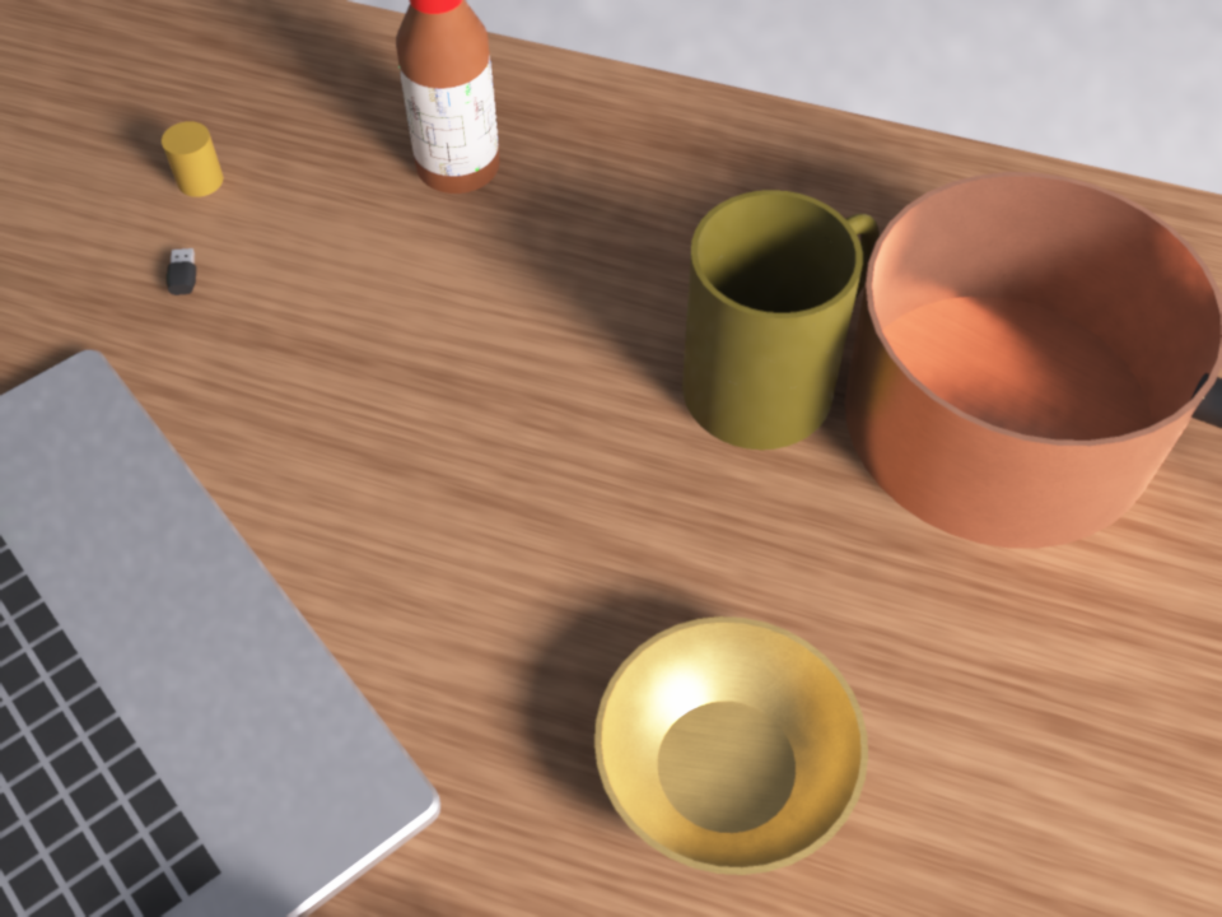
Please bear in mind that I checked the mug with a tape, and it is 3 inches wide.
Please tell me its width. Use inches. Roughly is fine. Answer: 3 inches.
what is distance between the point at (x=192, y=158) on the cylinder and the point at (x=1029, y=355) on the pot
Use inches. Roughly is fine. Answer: 18 inches.
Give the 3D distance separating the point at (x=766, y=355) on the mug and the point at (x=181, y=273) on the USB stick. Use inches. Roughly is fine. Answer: 13 inches.
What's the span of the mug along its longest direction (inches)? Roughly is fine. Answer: 5 inches.
